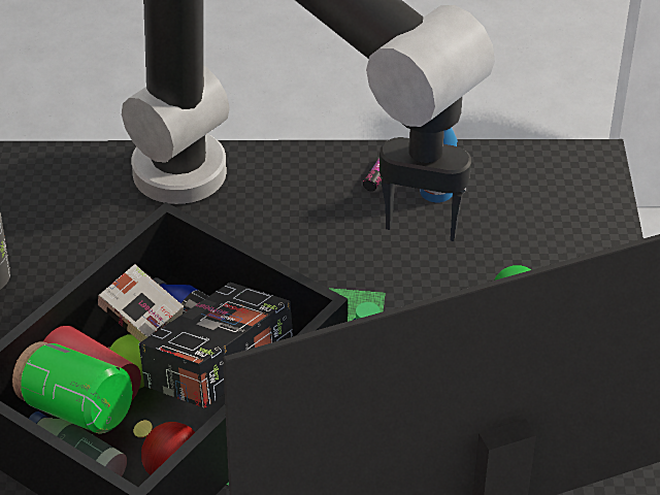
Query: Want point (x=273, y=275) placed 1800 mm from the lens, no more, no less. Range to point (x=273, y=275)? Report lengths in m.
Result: It's 2.3 m away.
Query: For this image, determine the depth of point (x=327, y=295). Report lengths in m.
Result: Approximately 2.26 m.
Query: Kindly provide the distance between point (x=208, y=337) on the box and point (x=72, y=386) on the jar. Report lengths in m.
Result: They're about 0.17 m apart.
